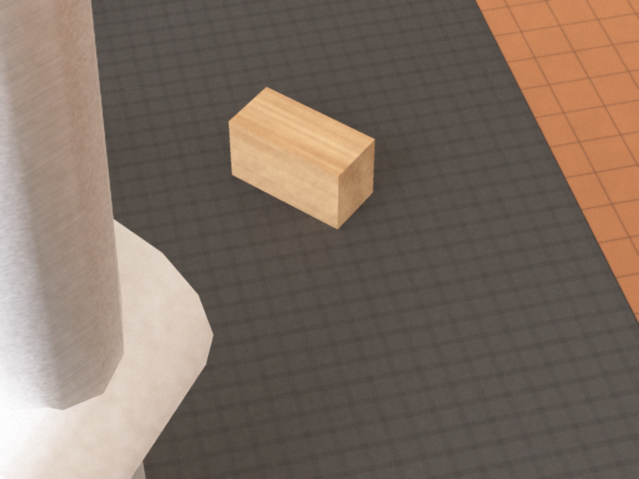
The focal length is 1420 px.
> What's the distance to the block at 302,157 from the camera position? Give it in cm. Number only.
63.3
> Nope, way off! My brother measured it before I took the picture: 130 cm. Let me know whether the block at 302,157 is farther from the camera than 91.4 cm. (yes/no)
yes
